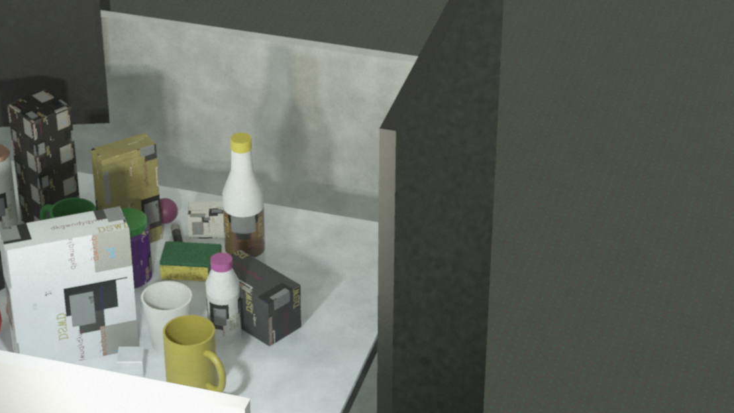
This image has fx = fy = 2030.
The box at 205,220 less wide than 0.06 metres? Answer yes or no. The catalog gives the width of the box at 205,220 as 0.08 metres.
No.
